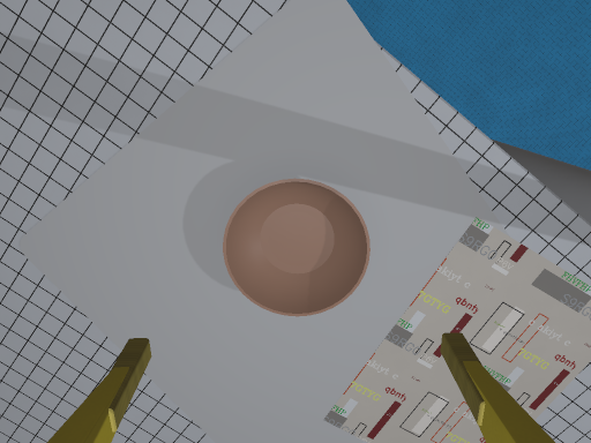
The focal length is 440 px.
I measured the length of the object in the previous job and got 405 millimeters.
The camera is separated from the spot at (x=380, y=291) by 478 millimeters.
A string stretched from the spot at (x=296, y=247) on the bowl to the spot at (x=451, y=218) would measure 162 millimeters.
